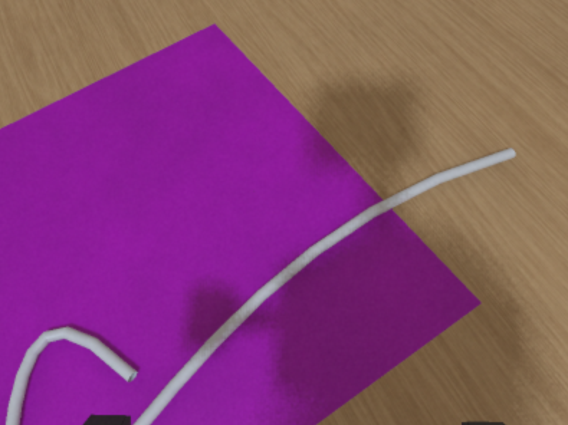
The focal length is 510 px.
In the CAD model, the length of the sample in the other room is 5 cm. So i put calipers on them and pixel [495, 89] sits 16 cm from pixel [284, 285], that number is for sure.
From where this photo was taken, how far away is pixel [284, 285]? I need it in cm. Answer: 23 cm
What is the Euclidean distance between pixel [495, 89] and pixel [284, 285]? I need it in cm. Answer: 16 cm
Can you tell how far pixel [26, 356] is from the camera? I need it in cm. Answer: 21 cm
